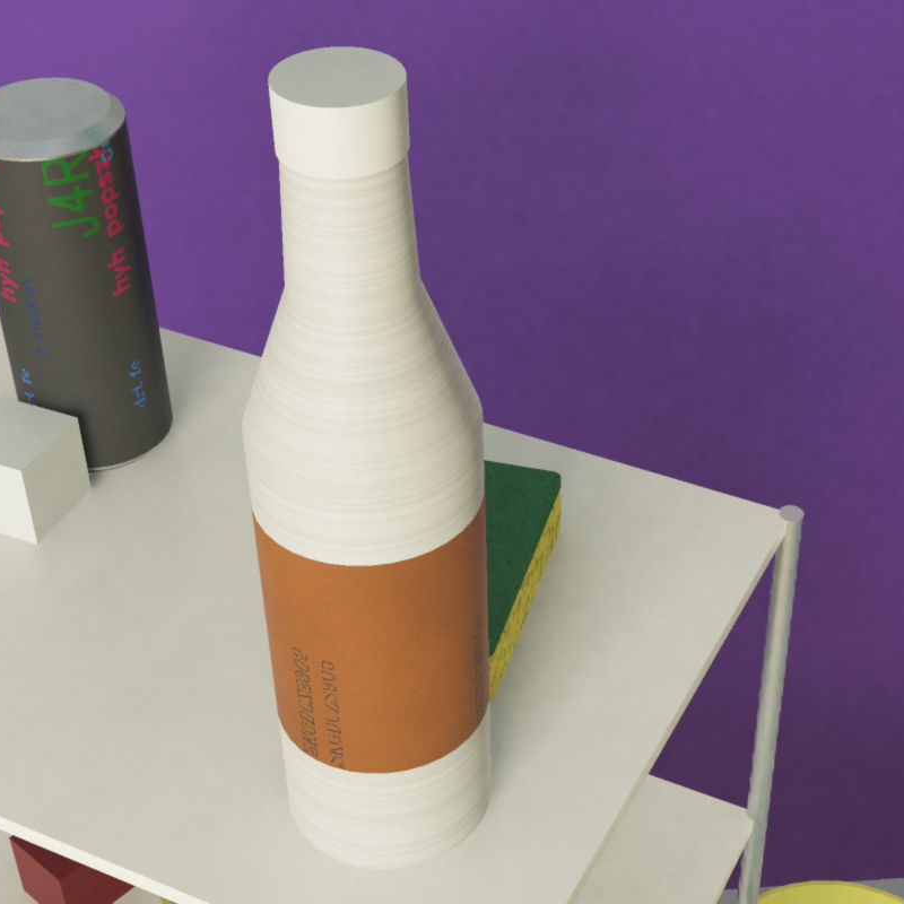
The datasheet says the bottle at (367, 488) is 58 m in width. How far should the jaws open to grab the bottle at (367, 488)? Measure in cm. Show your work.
58 m can't be right, so I'll go by the picture.
Distance ≈ 43.8 cm
Edge pixels: (246, 460), (482, 454)
Span in the image = √((482 − 246)² + (460 − 454)²) = 236 px
Focal length ≈ 1790 px
Actual span = distance × span in the image / focal length = 43.8 × 236 / 1790 = 5.8 cm
